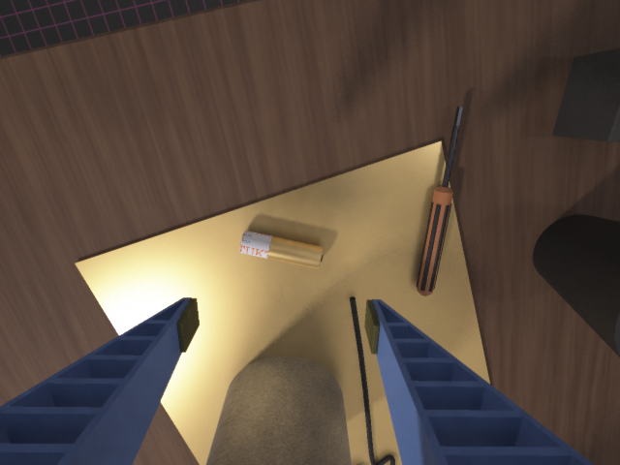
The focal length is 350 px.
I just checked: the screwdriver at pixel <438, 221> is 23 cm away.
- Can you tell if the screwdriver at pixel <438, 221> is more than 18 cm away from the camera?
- yes
